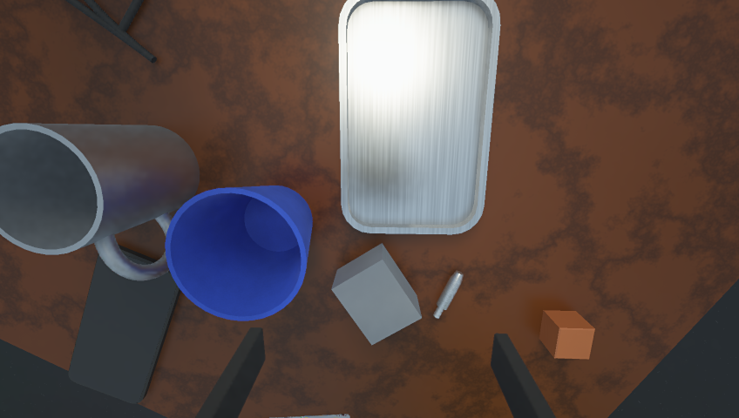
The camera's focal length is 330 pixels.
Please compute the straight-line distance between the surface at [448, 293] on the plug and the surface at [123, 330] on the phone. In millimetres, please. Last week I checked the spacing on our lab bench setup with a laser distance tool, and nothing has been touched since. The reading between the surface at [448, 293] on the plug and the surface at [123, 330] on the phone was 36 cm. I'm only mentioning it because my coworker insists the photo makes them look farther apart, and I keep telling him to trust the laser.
360 millimetres
